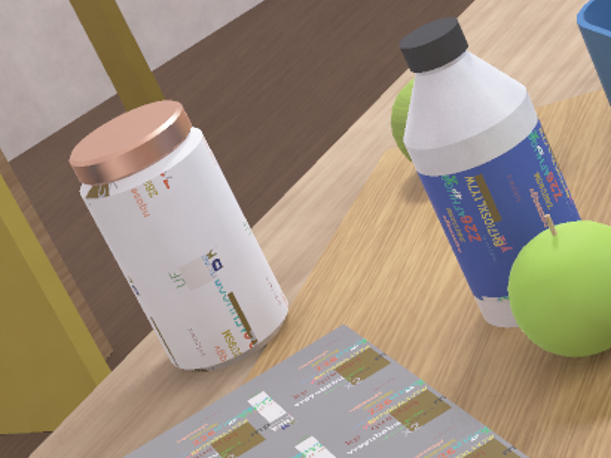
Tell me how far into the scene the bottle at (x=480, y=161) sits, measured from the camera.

~85.1 cm

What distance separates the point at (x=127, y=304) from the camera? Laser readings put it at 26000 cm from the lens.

It looks closer to 329.5 cm, so I'd double-check that 26000 cm.

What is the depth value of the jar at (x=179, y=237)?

~96.1 cm

